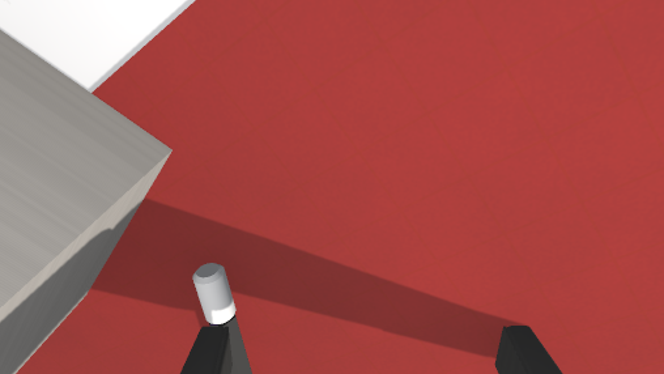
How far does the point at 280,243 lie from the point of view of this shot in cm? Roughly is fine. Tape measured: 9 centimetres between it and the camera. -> 9 centimetres
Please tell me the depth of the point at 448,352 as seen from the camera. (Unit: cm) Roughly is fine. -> 10 centimetres
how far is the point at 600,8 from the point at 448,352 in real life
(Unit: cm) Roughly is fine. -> 7 centimetres
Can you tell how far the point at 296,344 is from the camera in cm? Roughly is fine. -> 10 centimetres
